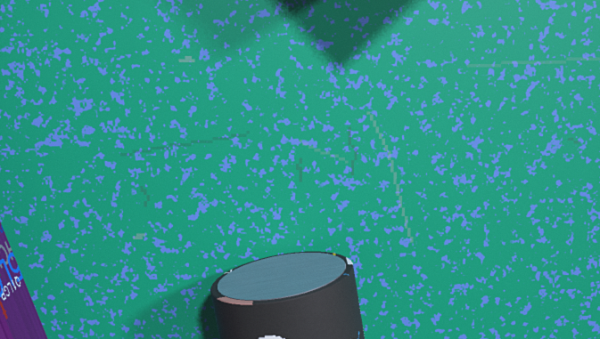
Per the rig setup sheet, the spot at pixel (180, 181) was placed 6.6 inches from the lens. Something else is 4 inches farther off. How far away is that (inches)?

10.6

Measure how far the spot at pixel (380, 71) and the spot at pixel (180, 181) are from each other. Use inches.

2.2

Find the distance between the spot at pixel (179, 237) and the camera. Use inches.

6.7

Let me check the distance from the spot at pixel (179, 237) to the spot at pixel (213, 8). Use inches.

2.2

